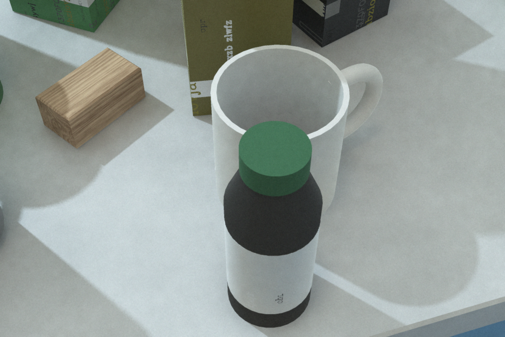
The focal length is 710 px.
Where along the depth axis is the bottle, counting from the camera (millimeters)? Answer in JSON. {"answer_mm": 297}
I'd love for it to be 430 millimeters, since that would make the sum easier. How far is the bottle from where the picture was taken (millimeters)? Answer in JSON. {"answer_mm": 297}
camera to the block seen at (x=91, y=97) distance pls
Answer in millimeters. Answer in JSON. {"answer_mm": 430}
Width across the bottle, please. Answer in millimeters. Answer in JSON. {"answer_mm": 42}
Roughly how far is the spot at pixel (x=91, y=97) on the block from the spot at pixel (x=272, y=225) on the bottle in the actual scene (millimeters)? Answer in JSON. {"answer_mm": 183}
